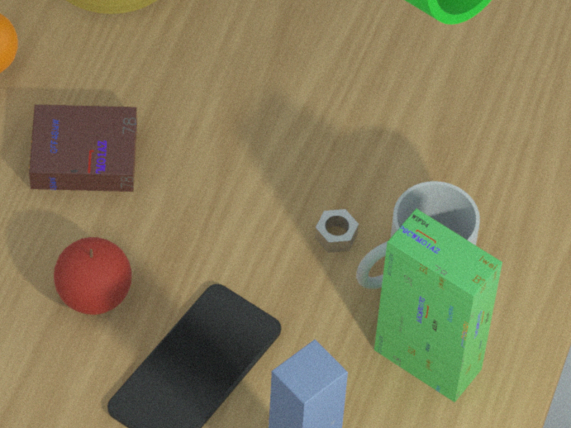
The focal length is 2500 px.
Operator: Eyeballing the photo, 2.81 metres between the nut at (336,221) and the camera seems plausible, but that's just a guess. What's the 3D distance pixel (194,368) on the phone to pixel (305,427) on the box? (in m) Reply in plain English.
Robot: approx 0.21 metres
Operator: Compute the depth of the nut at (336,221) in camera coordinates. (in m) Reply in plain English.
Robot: 2.15 metres or so.
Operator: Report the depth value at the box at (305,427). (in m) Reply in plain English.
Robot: It's 1.88 metres away.
